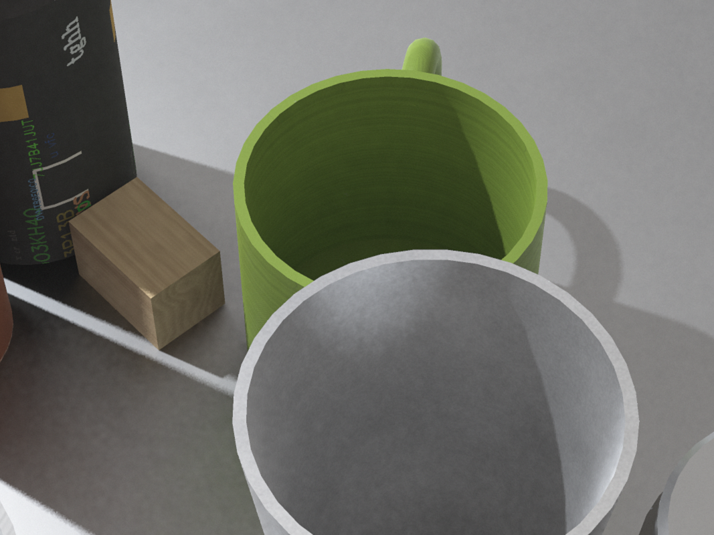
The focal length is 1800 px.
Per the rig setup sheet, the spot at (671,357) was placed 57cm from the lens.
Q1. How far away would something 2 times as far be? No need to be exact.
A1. 114cm

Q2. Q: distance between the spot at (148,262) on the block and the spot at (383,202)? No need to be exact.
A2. roughly 8cm

